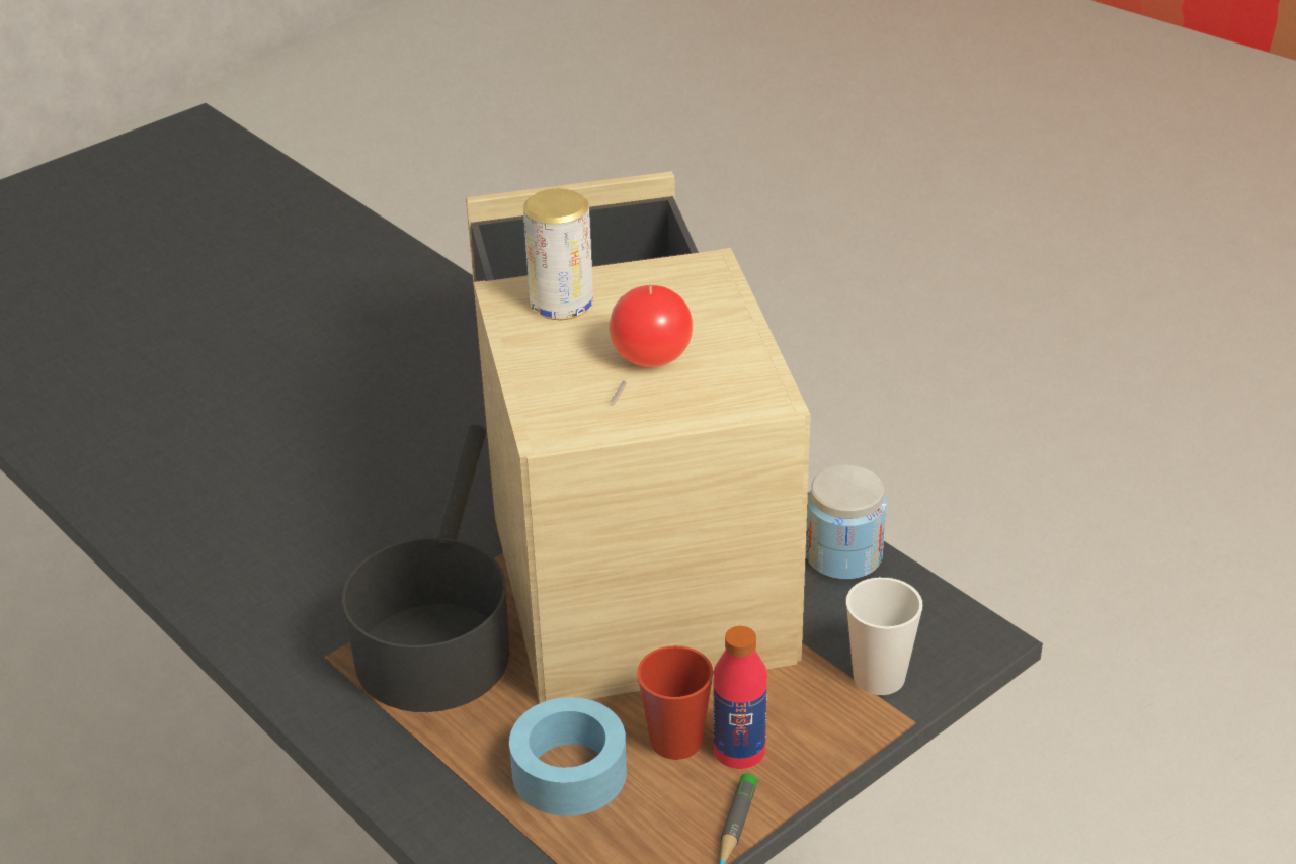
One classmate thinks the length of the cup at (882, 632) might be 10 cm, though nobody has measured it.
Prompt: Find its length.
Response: approximately 12 cm

